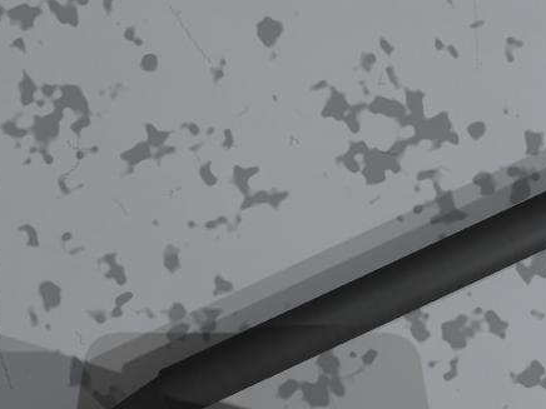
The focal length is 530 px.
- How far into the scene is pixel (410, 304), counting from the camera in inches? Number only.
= 4.1
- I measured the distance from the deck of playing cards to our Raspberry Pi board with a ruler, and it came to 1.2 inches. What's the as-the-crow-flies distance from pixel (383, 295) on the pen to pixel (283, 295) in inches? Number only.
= 0.8
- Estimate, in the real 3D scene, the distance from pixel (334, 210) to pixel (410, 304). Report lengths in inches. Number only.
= 1
